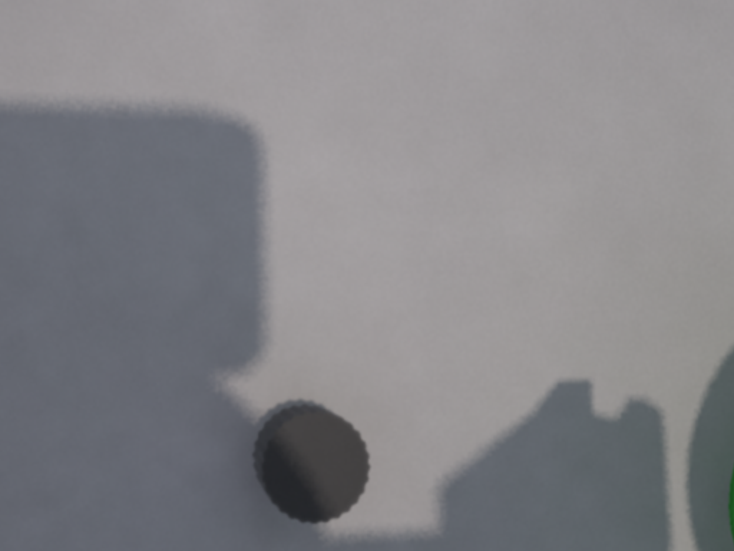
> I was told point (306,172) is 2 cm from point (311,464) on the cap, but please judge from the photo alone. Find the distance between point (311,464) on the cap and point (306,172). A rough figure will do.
5 cm
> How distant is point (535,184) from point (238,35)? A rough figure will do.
6 cm
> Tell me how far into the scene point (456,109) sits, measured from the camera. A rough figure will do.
15 cm
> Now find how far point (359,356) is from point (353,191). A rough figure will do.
3 cm
